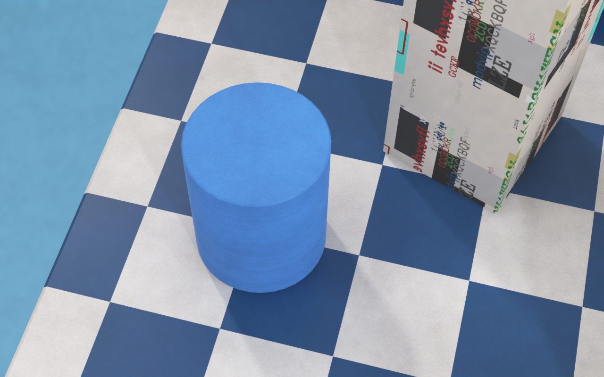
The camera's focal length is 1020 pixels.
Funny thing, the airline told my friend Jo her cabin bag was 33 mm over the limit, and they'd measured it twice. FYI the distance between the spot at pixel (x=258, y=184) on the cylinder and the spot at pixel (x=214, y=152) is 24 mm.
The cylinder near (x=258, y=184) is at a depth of 412 mm.
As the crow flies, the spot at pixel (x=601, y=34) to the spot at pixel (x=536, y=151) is 93 mm.
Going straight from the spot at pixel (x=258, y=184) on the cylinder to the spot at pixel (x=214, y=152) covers 24 mm.
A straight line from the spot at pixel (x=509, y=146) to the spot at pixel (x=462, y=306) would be 78 mm long.
